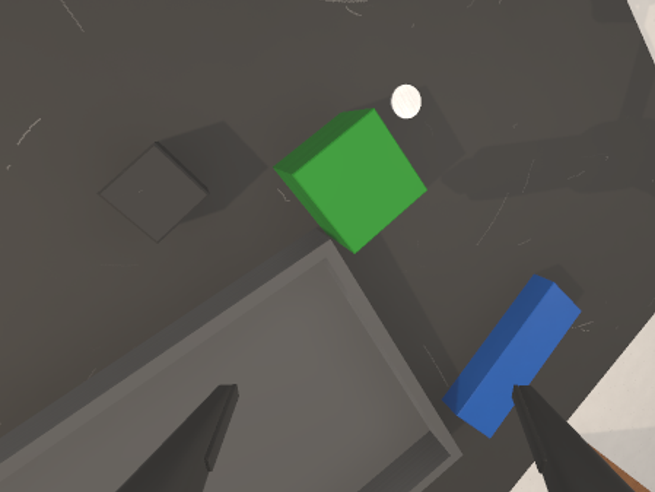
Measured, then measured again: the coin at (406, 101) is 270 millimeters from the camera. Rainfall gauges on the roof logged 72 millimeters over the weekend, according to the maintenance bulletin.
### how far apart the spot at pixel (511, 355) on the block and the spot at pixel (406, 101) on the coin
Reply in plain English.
I get 197 millimeters.

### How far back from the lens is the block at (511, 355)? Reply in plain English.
The depth is 318 millimeters.

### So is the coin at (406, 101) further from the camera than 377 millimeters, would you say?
no

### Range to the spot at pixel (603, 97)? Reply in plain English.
The camera is 317 millimeters from the spot at pixel (603, 97).

